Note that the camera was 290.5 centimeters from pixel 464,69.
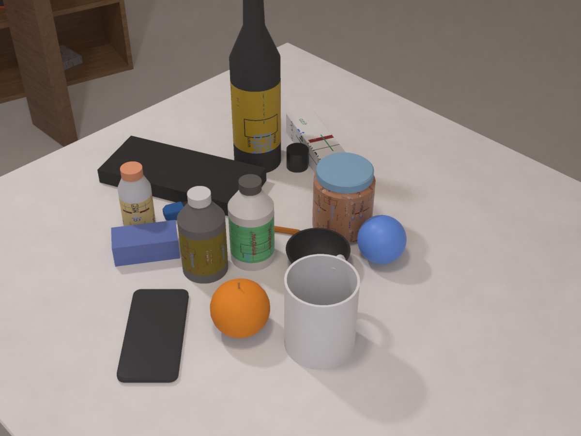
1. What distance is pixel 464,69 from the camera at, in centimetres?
290.5 cm
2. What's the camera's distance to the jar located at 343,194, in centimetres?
Around 107.5 cm
